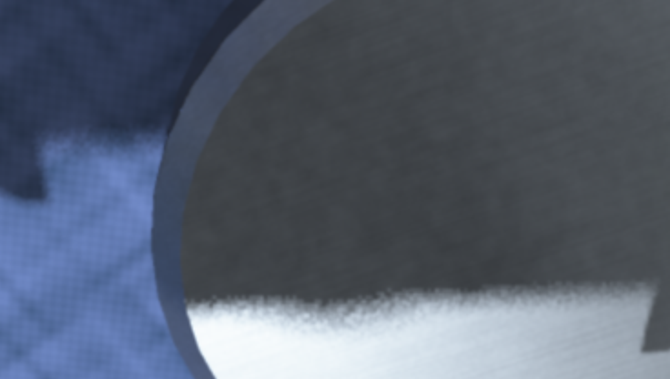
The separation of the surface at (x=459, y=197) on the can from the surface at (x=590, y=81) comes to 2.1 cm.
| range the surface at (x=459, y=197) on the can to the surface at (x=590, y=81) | 2.1 cm |
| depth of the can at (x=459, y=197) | 10.4 cm |
